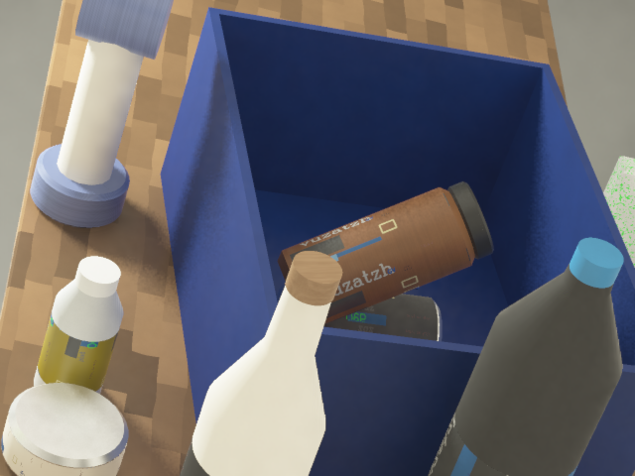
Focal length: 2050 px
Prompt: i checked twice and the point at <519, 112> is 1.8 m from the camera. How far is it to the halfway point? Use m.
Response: 0.9

